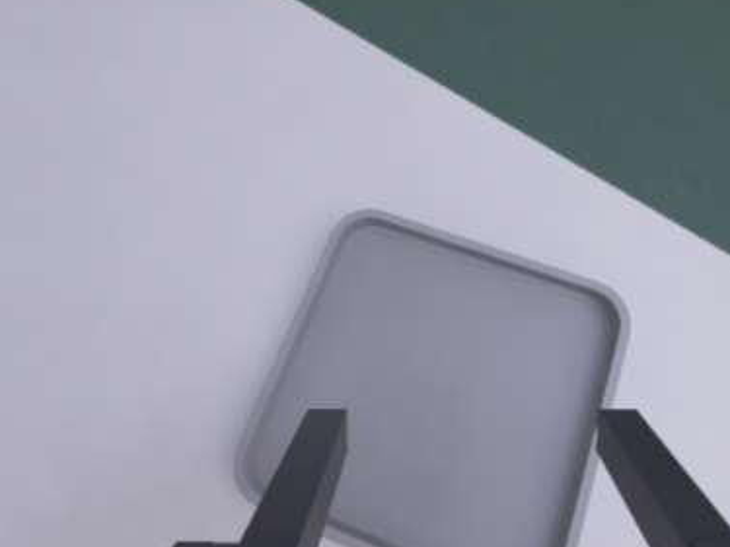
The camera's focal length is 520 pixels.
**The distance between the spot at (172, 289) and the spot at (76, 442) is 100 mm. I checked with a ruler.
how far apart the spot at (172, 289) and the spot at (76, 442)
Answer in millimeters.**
100 mm

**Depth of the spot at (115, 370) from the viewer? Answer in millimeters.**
347 mm

